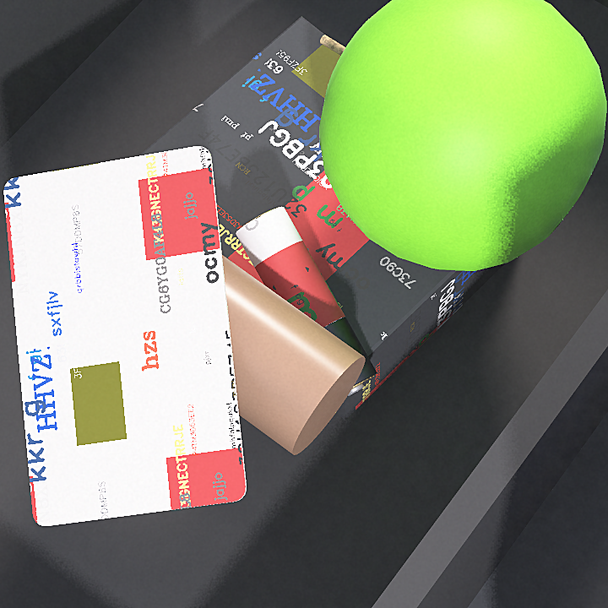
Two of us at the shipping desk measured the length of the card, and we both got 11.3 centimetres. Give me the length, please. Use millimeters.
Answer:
113 mm
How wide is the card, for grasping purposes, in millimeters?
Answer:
about 71 mm
